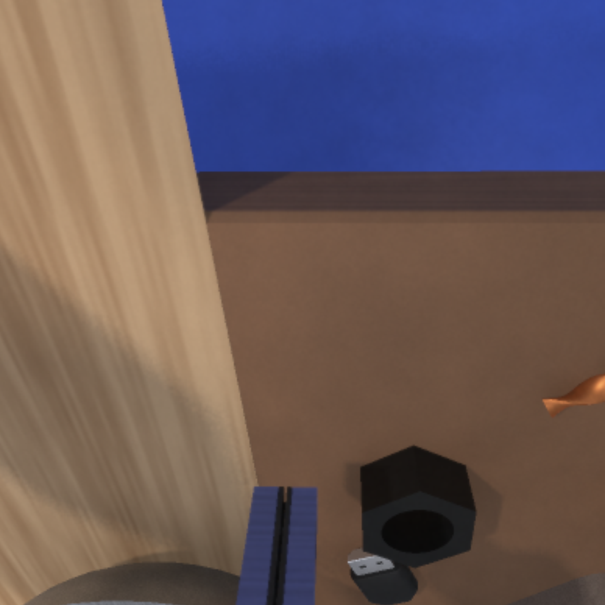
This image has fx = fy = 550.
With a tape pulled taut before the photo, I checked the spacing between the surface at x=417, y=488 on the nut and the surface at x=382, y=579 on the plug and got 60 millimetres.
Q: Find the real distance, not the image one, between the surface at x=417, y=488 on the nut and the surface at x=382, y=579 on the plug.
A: 60 millimetres
